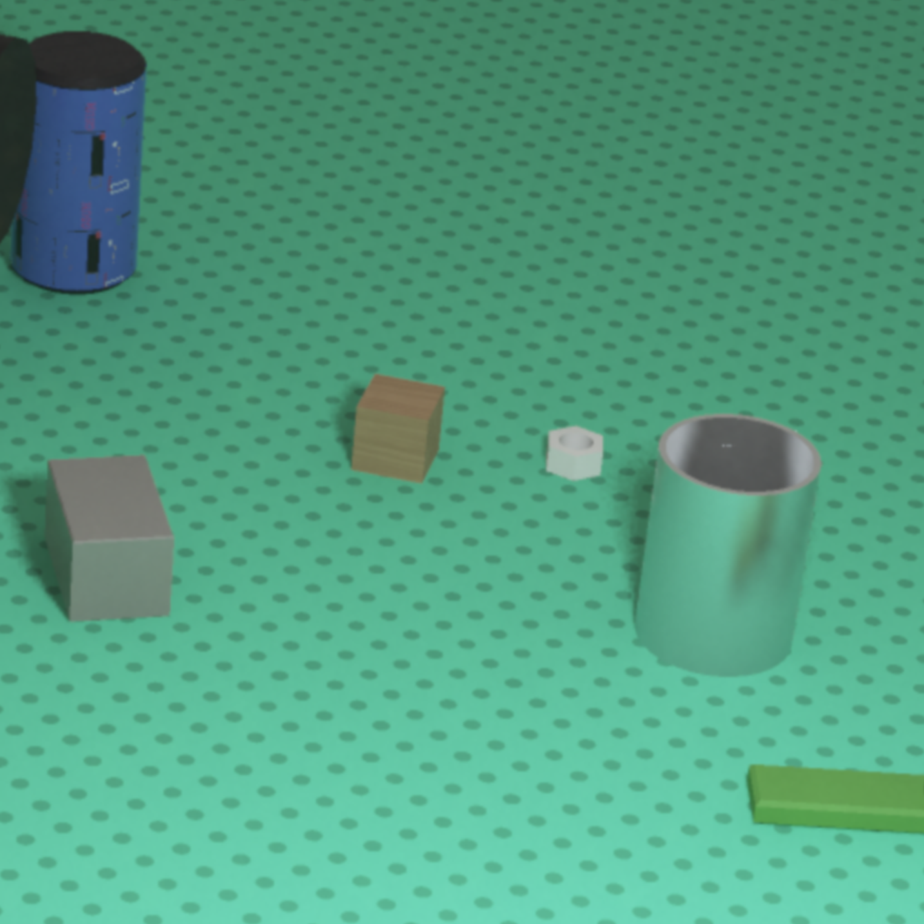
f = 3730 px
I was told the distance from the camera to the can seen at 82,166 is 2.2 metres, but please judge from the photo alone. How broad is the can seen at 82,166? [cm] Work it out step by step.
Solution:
Distance ≈ 188.9 cm
Opposite edges: (29, 160), (140, 165)
Size in pixels = sqrt((140 - 29)^2 + (165 - 160)^2) = 111 px
Real size = distance * size in pixels / focal length = 188.9 * 111 / 3730 = 5.6 cm
